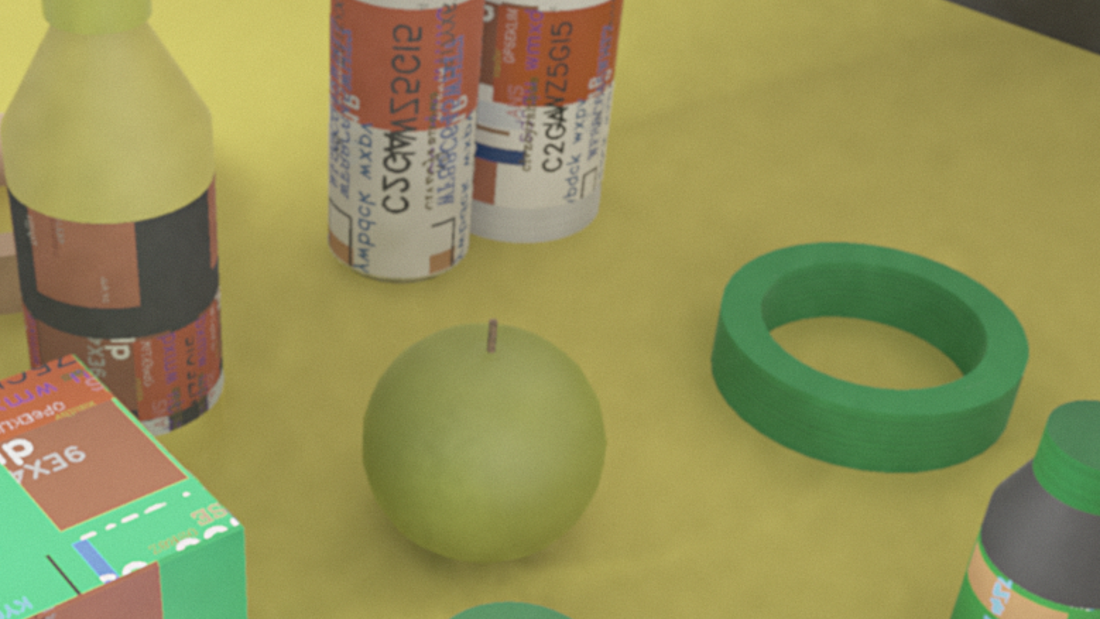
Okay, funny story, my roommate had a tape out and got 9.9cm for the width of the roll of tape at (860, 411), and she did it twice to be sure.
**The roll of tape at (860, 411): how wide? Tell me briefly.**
9.9cm

